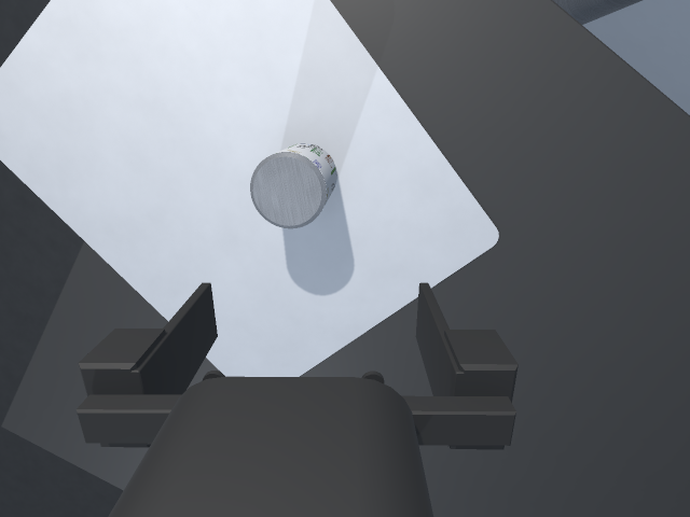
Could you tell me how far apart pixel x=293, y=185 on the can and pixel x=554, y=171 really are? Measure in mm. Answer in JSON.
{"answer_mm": 303}
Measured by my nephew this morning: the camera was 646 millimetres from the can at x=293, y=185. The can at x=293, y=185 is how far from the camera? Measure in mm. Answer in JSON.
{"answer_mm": 646}
